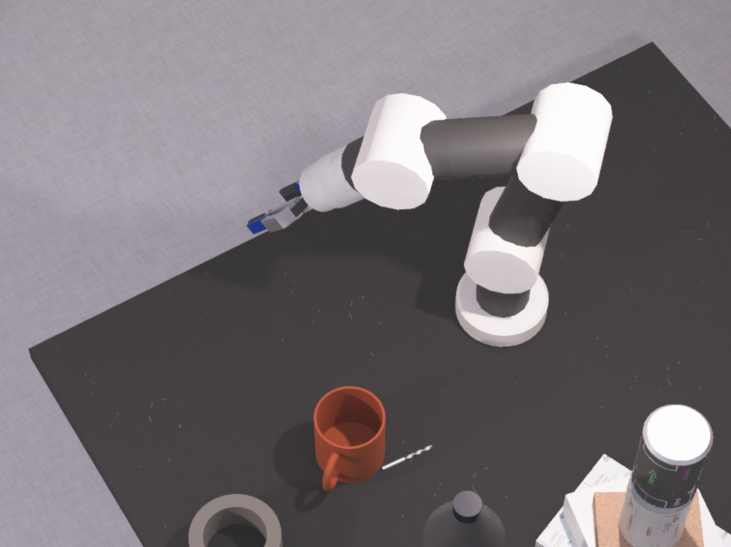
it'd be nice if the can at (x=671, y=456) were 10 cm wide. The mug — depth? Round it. 232 cm
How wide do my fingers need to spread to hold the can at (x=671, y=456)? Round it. 7 cm
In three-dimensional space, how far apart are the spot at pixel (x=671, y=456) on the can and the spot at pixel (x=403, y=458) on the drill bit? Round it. 44 cm
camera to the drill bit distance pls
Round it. 230 cm
